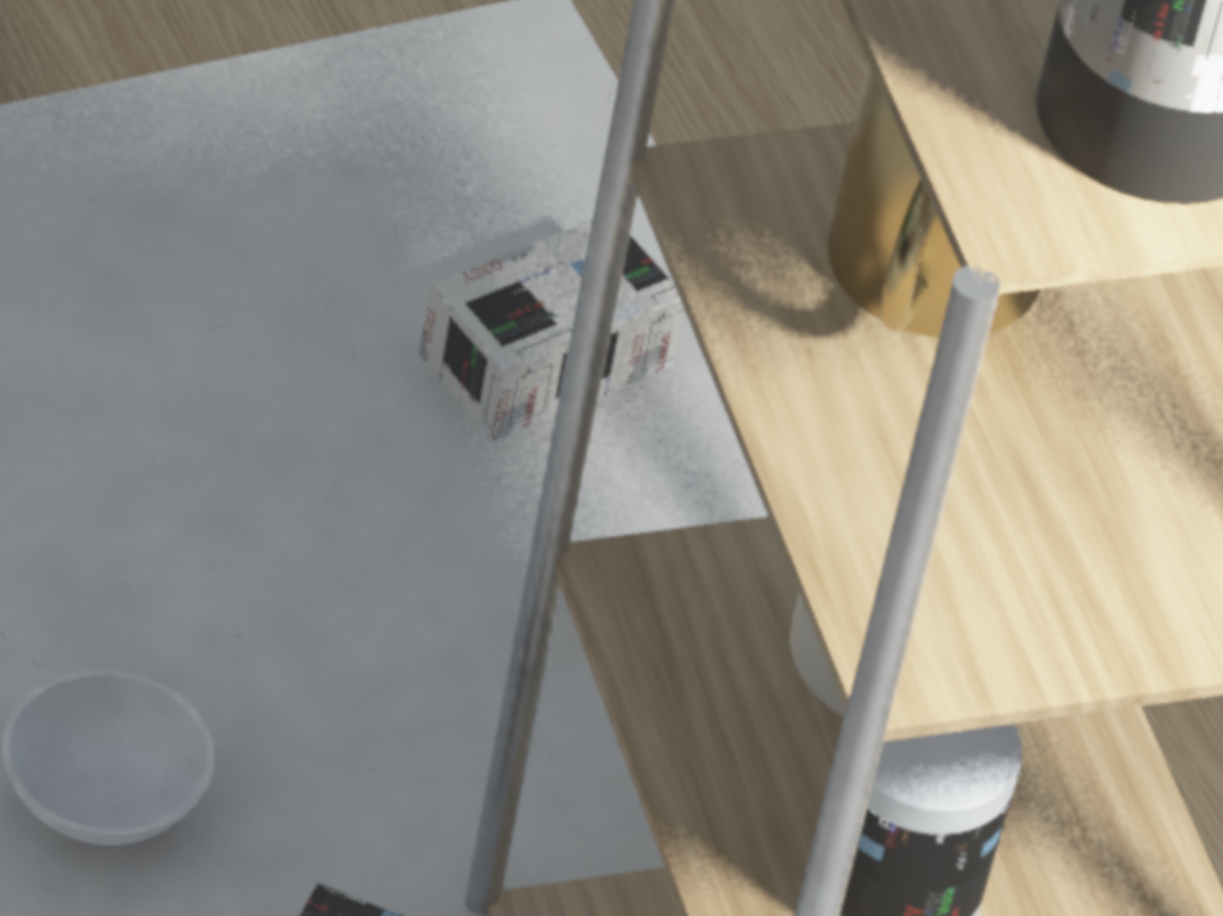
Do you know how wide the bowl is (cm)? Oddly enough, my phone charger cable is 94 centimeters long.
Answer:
8 centimeters
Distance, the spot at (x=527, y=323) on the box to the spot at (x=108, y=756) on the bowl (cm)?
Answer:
28 centimeters
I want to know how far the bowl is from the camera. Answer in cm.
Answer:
256 centimeters
